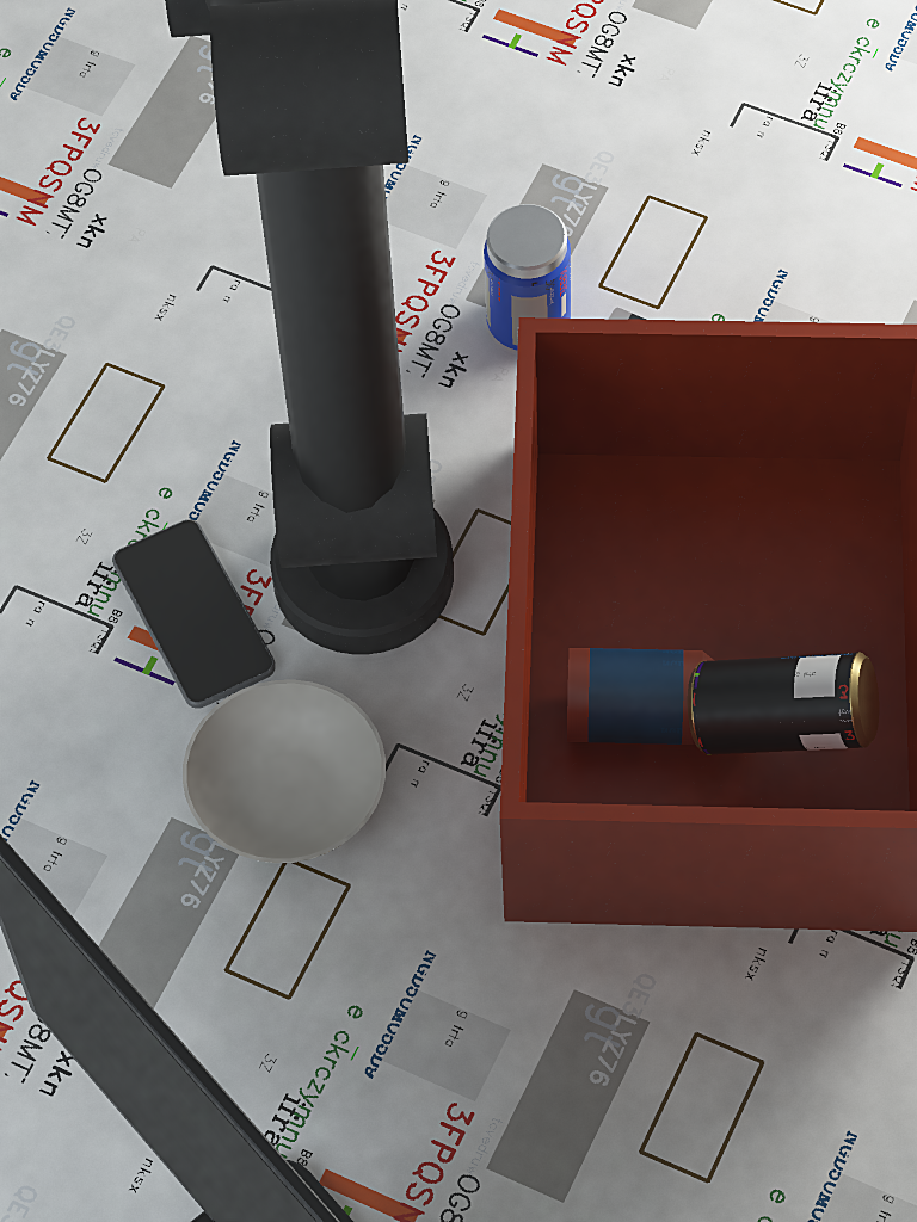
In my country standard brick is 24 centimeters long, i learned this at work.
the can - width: 7 centimeters
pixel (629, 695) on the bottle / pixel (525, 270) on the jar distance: 35 centimeters
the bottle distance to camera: 239 centimeters
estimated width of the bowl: 14 centimeters
